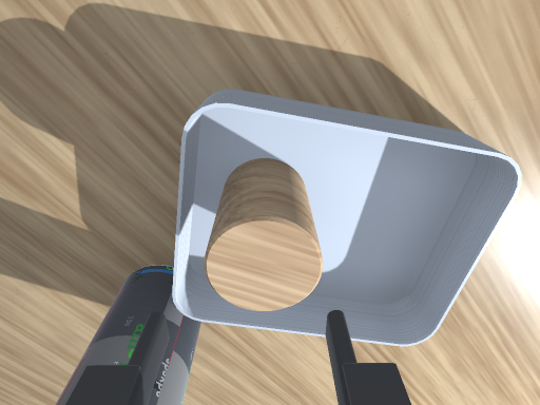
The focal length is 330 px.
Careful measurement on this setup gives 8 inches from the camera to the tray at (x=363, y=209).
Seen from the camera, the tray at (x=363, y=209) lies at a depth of 8 inches.
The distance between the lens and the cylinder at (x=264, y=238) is 5 inches.
